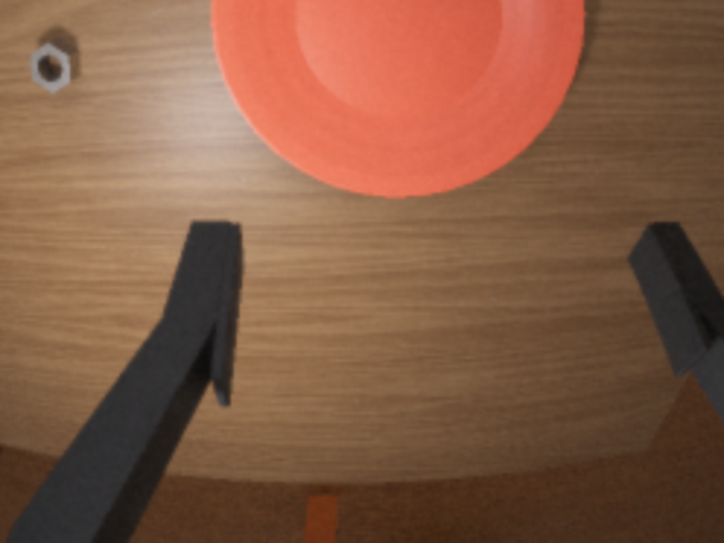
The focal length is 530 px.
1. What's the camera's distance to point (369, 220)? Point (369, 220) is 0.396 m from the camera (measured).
0.396 m
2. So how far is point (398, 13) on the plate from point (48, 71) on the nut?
About 0.246 m
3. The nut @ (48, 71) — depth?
About 0.307 m
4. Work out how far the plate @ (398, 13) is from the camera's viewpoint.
About 0.3 m
